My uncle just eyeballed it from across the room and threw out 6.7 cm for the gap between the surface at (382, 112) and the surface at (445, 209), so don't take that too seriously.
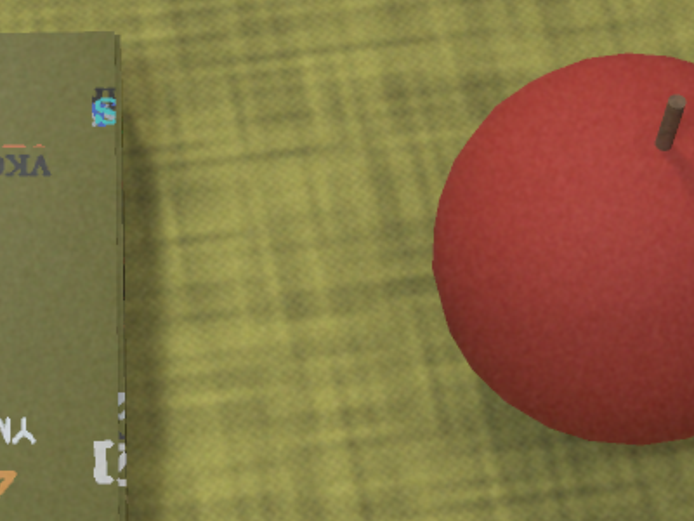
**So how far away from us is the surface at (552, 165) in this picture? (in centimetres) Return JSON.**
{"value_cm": 33.3}

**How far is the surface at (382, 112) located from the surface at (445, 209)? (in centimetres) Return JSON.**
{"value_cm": 5.7}

